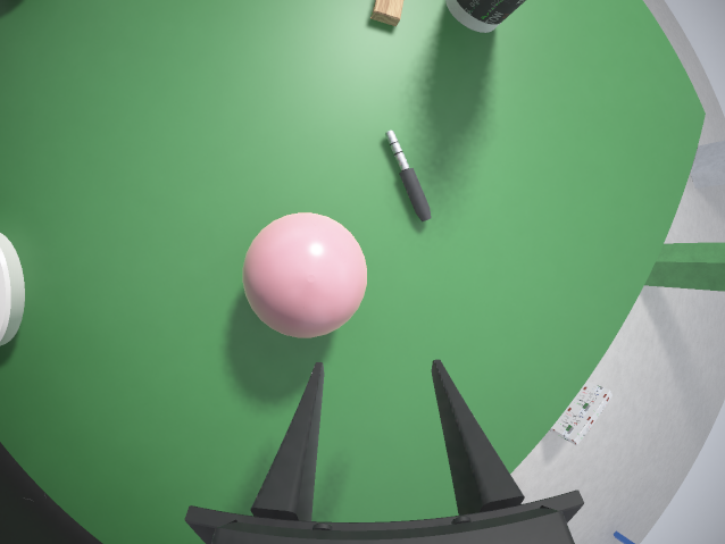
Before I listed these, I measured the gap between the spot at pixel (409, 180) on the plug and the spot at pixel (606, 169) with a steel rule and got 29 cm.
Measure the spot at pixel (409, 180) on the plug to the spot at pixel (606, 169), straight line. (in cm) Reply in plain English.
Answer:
The spot at pixel (409, 180) on the plug and the spot at pixel (606, 169) are 29 centimetres apart.
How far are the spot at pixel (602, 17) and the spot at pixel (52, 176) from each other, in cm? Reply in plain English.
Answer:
As the crow flies, the spot at pixel (602, 17) to the spot at pixel (52, 176) is 77.1 centimetres.
